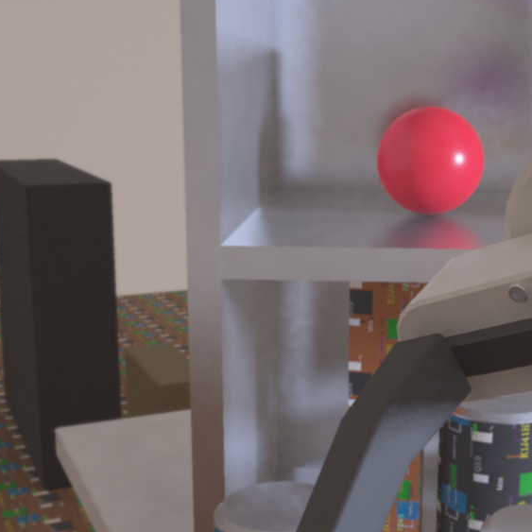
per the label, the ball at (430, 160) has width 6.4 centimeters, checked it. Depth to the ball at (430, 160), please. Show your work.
Actual span: about 6.4 cm (from the question)
Edge pixels: (377, 160), (483, 160)
Apparent span = 483 - 377 = 106 px
Focal length: about 970 px
Distance = focal length * actual span / apparent span = 970 * 6.4 / 106 = 58.6 cm
